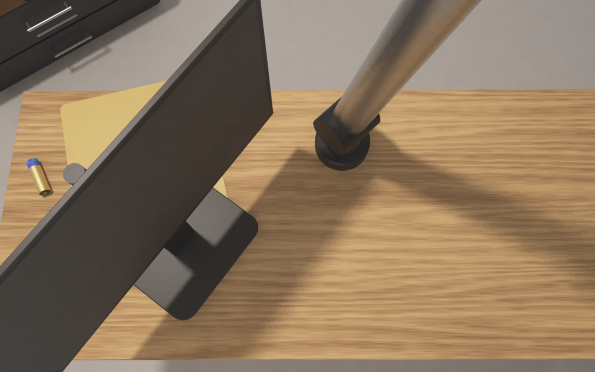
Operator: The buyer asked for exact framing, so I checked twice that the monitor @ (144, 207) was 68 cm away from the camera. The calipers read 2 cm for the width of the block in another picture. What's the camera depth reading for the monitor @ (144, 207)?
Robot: 68 cm
